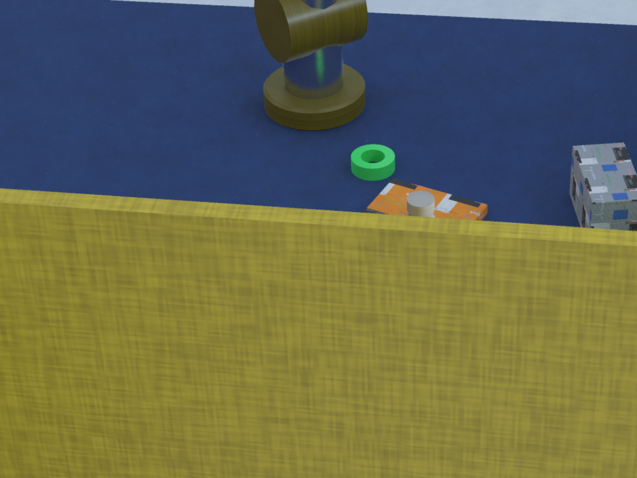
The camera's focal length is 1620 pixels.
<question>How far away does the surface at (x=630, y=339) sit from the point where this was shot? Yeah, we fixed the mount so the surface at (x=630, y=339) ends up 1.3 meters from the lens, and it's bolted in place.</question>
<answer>1.3 meters</answer>
